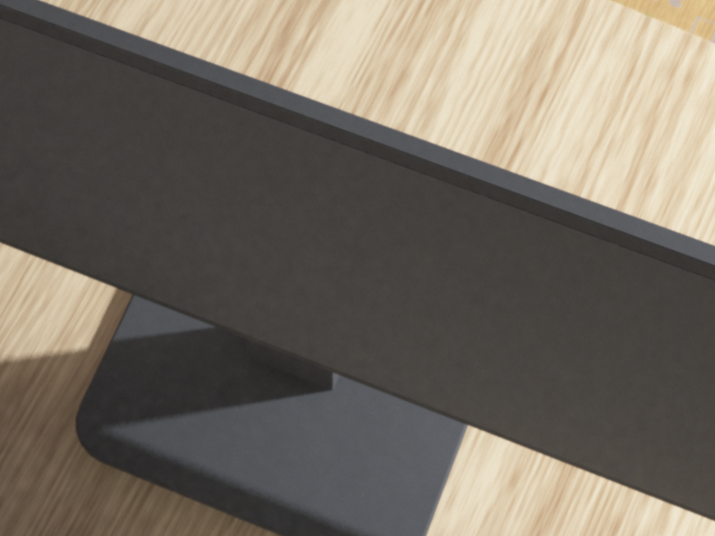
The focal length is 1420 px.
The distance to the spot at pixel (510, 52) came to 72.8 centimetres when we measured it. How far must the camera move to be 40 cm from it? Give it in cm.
32.8 cm.
